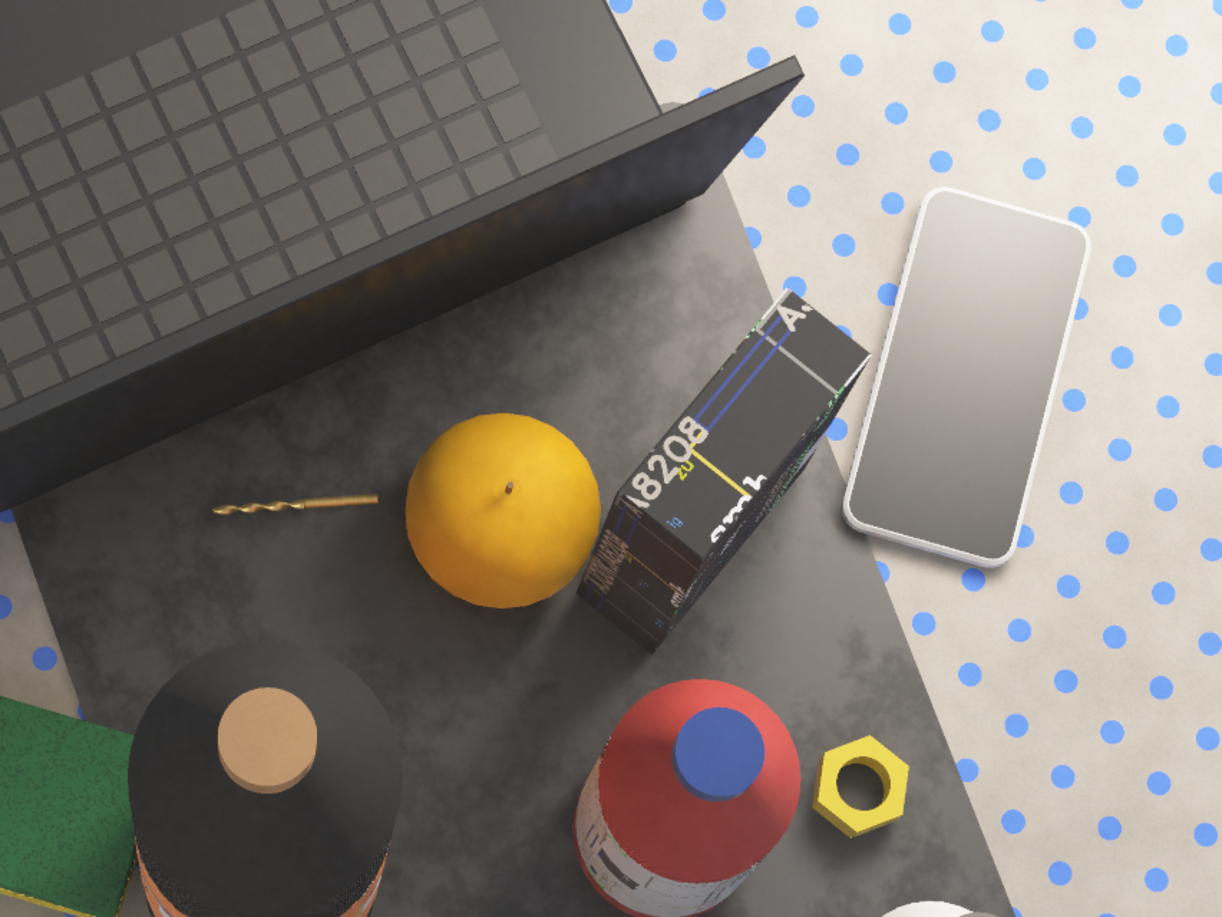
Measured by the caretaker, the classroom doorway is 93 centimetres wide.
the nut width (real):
4 centimetres.
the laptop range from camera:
163 centimetres.
